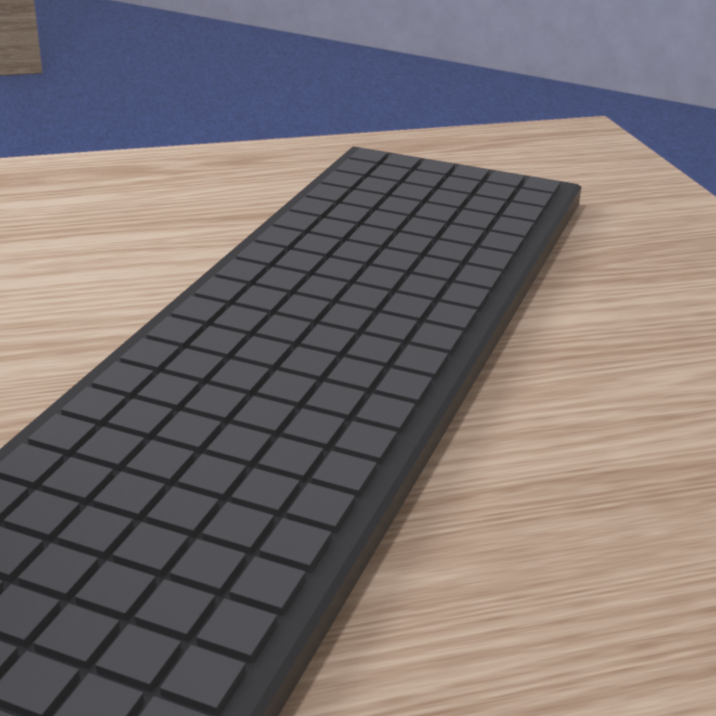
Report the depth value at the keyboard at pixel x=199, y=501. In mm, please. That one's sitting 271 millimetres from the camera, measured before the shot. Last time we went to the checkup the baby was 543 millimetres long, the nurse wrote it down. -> 271 millimeters
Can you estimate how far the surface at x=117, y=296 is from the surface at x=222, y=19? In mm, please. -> approx. 2599 millimeters
